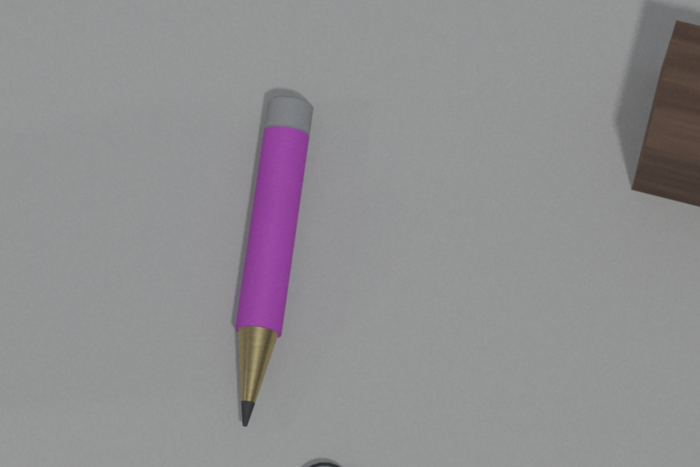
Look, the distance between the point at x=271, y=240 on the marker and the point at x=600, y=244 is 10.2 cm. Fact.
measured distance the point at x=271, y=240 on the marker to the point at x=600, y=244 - 10.2 cm.
